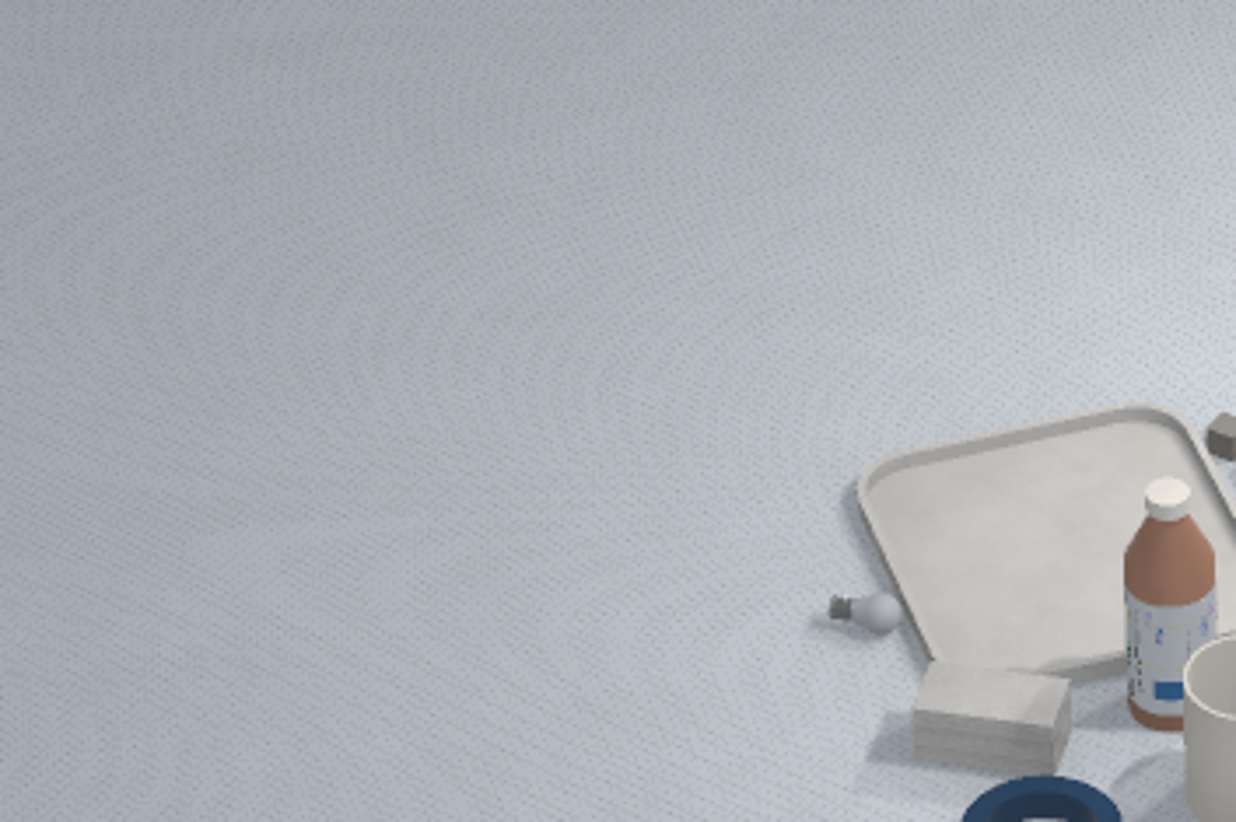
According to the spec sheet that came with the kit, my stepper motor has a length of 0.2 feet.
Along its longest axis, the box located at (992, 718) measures 0.3 feet.
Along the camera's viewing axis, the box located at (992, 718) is 13.5 feet out.
